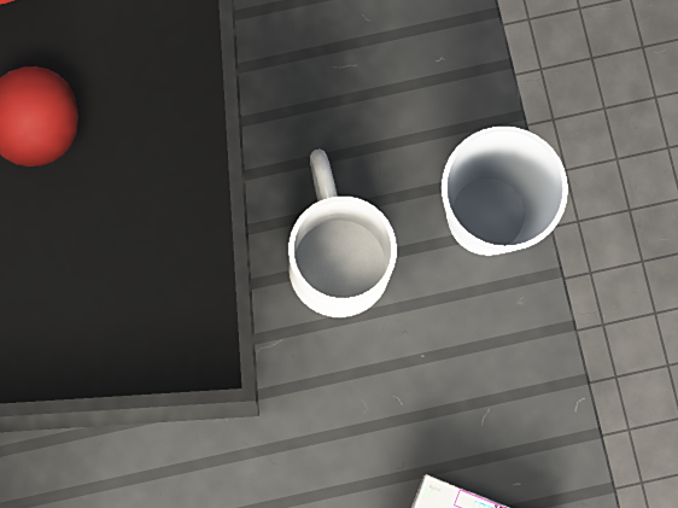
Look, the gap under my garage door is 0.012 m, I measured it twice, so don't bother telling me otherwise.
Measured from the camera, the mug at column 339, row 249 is 1.43 m away.
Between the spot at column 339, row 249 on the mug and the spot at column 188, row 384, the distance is 0.13 m.
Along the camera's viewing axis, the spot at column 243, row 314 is 1.25 m out.
